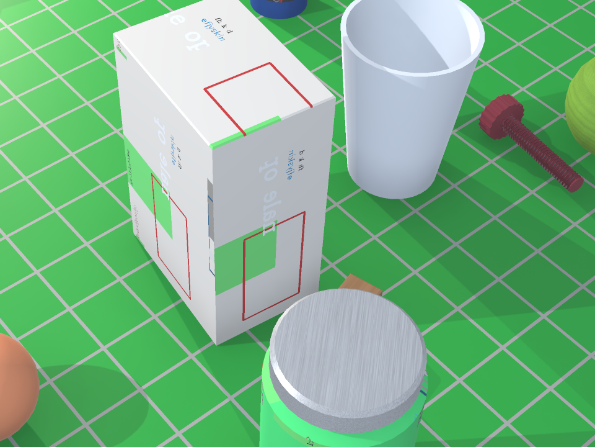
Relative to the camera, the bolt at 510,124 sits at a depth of 71 cm.
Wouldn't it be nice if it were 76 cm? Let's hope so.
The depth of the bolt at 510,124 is 71 cm.
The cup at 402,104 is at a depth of 61 cm.
